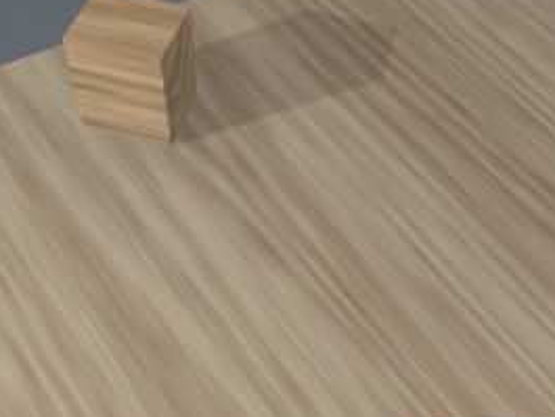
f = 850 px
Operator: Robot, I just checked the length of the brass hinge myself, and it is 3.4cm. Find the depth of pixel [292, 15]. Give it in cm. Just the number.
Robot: 36.2
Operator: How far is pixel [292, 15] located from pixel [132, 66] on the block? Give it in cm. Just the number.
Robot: 9.8
